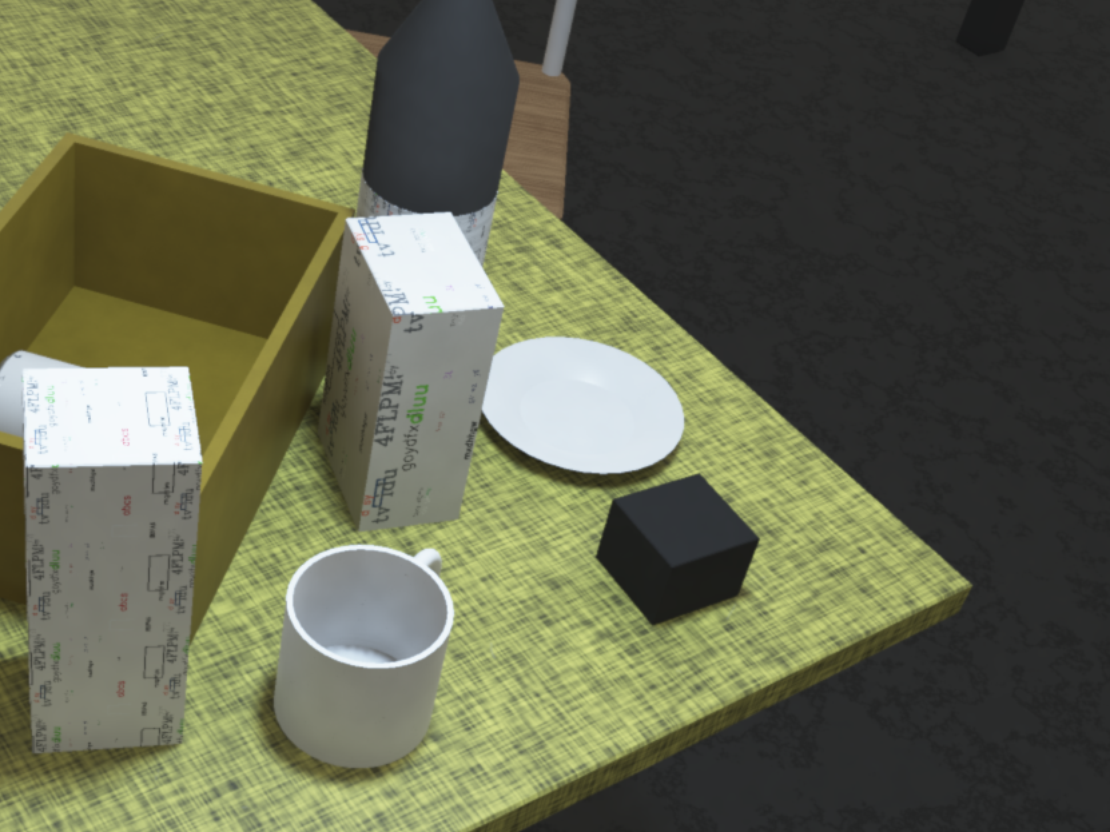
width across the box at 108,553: 7.8 cm.
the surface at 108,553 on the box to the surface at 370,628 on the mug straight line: 20.9 cm.
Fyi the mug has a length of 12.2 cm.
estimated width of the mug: 8.6 cm.
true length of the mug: 12.2 cm.
